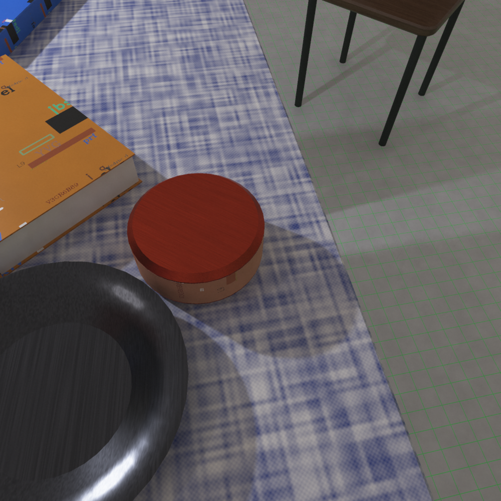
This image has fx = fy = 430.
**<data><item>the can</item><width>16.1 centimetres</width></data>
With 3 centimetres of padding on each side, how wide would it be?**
It works out to 22.1 centimetres.

